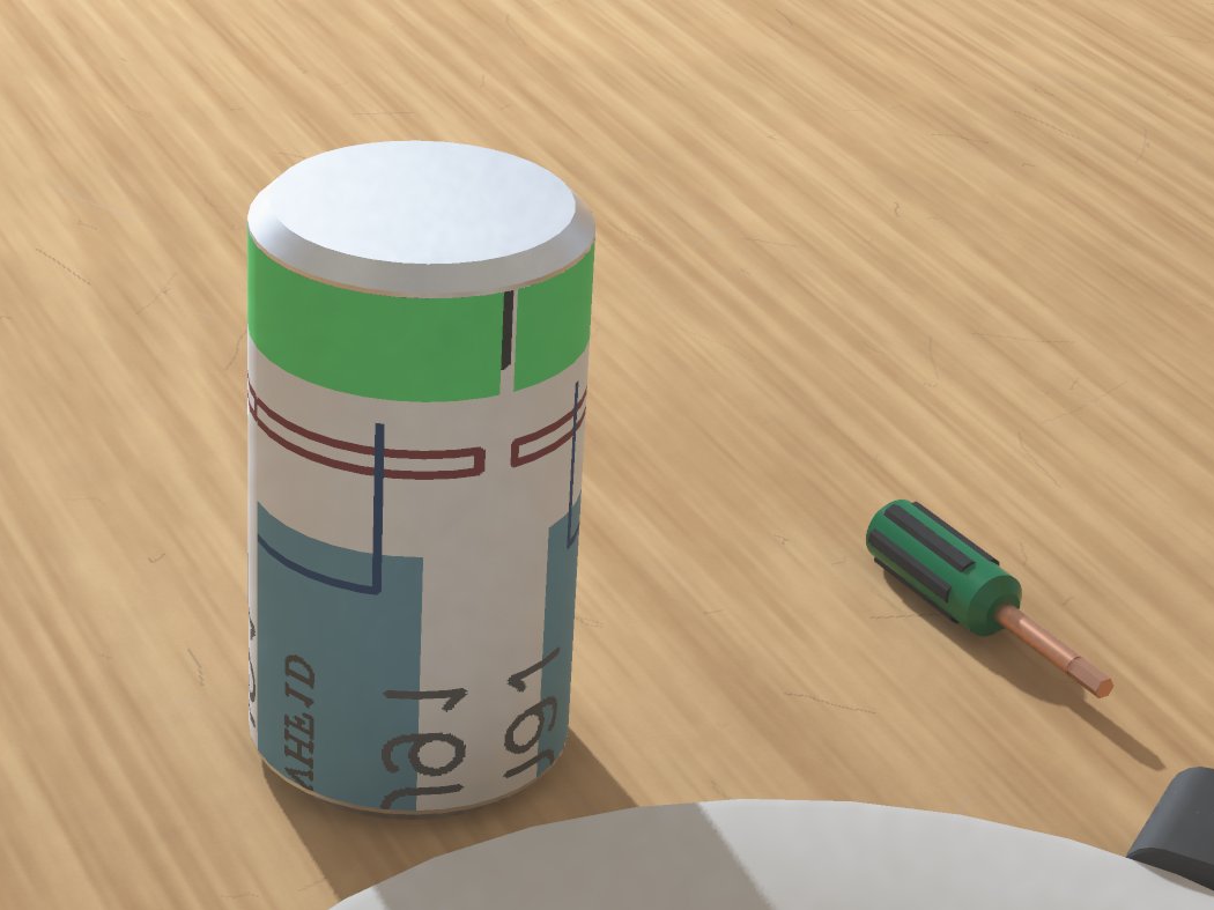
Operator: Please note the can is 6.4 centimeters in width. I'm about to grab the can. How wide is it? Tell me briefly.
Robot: 6.4 centimeters
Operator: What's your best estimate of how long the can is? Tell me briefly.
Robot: 13.2 centimeters end to end.
